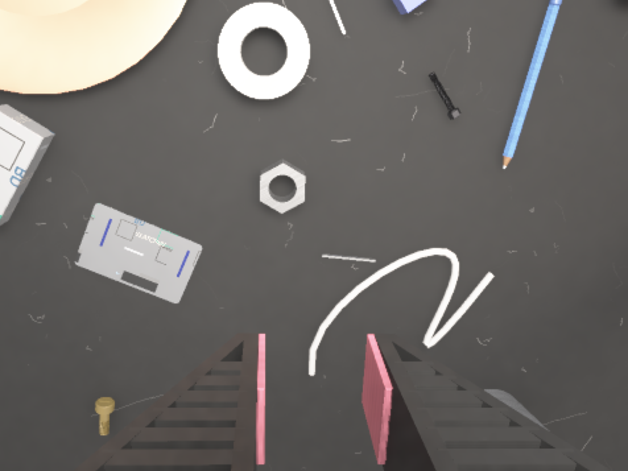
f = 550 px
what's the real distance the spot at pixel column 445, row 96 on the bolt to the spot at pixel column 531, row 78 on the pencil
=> Approximately 6cm
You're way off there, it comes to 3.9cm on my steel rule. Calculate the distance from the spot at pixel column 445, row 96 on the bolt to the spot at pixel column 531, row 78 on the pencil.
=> 3.9cm
